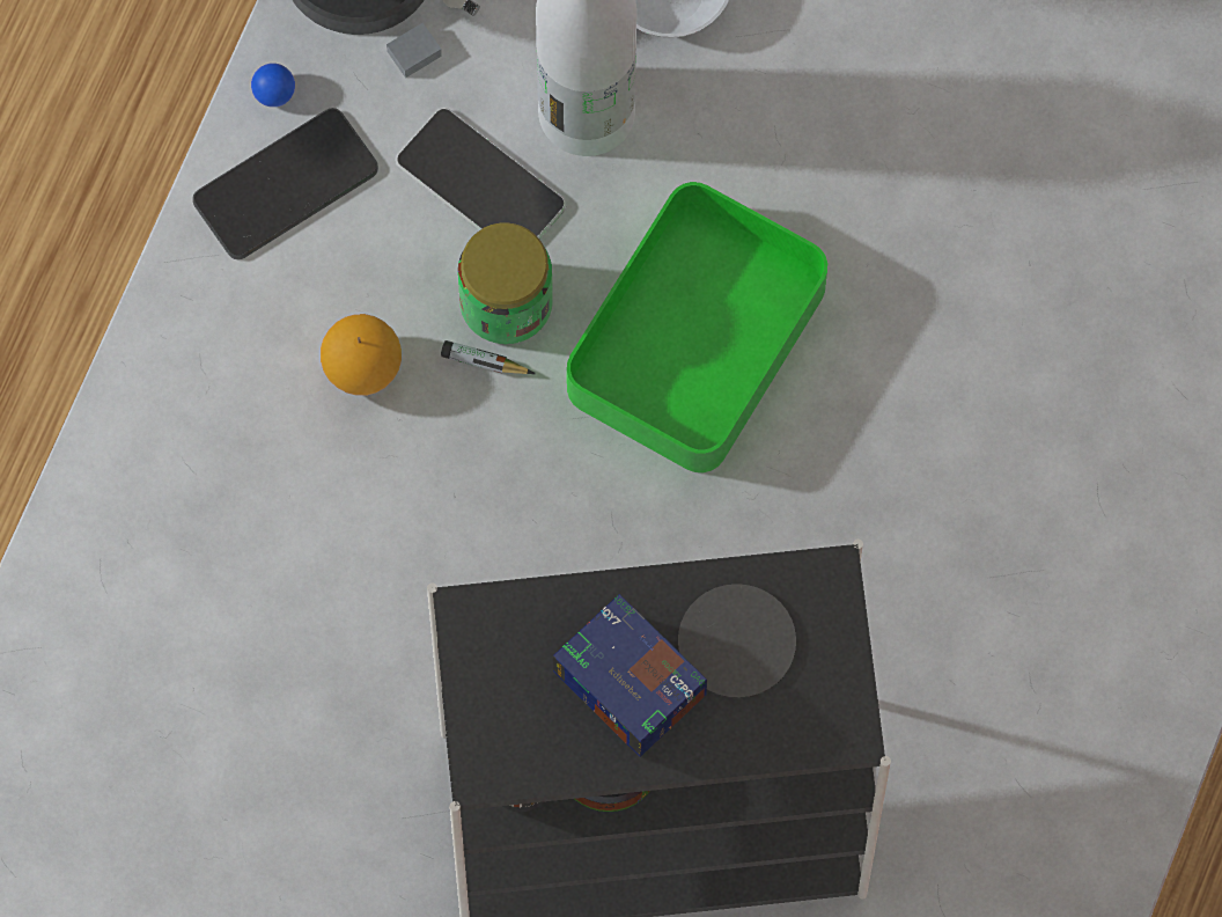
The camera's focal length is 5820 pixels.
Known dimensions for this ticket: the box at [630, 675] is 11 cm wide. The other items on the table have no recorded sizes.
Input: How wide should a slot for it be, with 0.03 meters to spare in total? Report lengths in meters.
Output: 0.14 meters
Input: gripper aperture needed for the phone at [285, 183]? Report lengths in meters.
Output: 0.08 meters
